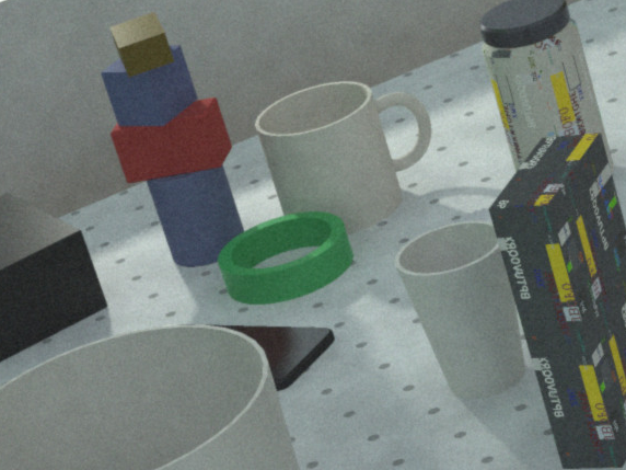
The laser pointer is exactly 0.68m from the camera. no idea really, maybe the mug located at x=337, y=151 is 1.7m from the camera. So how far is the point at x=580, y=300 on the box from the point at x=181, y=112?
They're about 0.53m apart.
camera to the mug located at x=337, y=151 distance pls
It's about 2.06m away.
